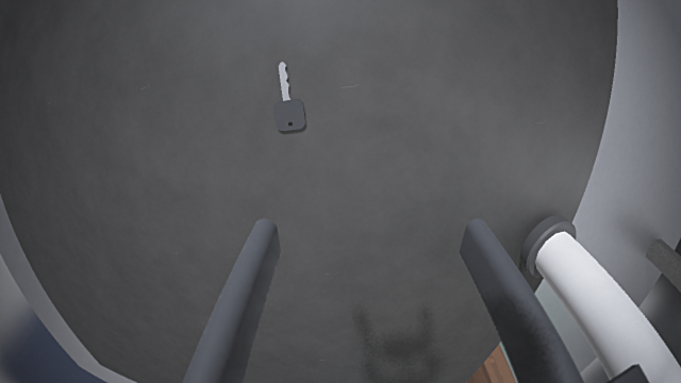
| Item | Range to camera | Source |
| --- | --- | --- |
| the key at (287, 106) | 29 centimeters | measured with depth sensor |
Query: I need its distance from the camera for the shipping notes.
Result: 29 centimeters.
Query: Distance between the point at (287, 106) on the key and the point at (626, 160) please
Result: 264 centimeters.
